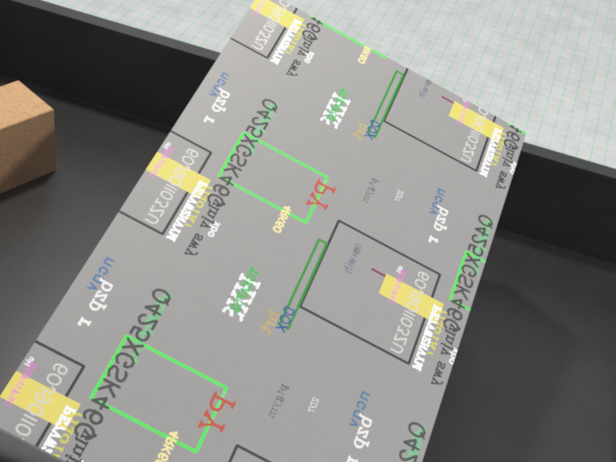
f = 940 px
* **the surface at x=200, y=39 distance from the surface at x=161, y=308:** 170.5cm
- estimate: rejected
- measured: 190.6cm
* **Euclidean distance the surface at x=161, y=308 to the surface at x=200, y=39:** 190.6cm
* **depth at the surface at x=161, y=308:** 50.6cm
